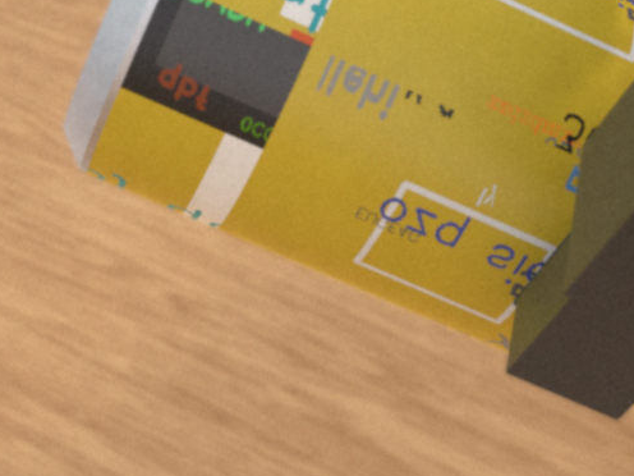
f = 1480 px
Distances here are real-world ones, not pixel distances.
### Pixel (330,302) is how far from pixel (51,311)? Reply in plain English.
From pixel (51,311) to pixel (330,302) it is 32.2 centimeters.

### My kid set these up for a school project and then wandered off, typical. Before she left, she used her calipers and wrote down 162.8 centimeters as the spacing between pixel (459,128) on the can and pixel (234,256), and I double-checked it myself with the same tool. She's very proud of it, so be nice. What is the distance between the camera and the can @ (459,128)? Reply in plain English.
The can @ (459,128) has a depth from the camera of 17.3 centimeters.

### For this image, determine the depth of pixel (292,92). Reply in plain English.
Pixel (292,92) has a depth from the camera of 17.2 centimeters.

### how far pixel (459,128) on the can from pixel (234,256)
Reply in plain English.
A string stretched from pixel (459,128) on the can to pixel (234,256) would measure 162.8 centimeters.

